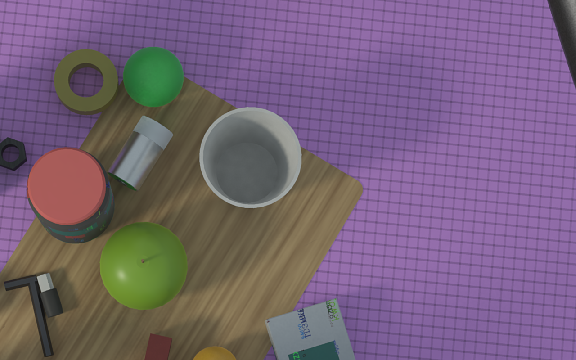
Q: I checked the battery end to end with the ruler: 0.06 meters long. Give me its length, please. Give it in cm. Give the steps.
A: True size = 6.0 cm, as given
There's nothing to calculate: the length is 6.0 cm.
